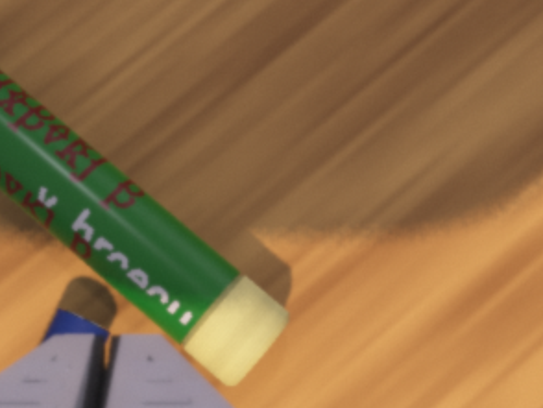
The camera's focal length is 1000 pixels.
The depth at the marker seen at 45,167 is 171 mm.
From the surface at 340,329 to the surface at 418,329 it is 14 mm.
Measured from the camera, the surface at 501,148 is 197 mm away.
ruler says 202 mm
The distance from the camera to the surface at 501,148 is 202 mm.
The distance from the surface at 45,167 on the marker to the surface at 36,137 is 6 mm.
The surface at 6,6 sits 198 mm from the camera.
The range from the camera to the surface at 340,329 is 193 mm.
